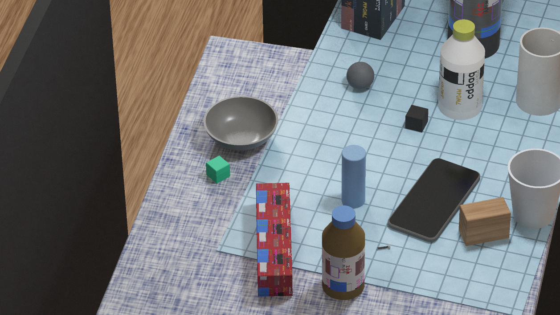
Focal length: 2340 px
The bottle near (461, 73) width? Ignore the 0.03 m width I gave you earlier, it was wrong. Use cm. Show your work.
Distance ~ 323.8 cm
Edges: (440, 68), (483, 70)
Apparent span = sqrt((483 - 440)**2 + (70 - 68)**2) = 43 px
Physical span = distance * apparent span / focal length = 323.8 * 43 / 2340 = 6.0 cm
